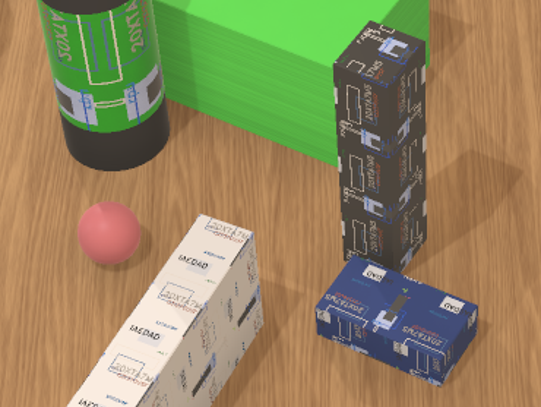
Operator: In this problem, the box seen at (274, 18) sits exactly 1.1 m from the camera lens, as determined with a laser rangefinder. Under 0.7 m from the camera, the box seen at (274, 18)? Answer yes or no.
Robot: No.
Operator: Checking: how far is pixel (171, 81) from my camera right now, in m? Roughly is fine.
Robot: Relative to the camera, pixel (171, 81) sits at a depth of 1.2 m.
